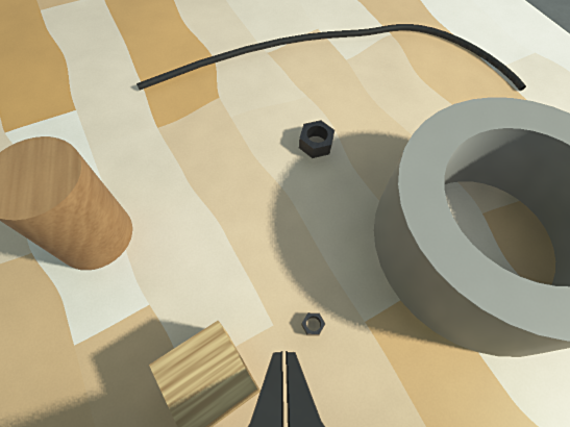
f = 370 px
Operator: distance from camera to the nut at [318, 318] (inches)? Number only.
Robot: 7
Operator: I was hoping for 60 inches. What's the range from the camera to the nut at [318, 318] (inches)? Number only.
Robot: 7
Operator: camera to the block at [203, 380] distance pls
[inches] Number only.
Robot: 5.6
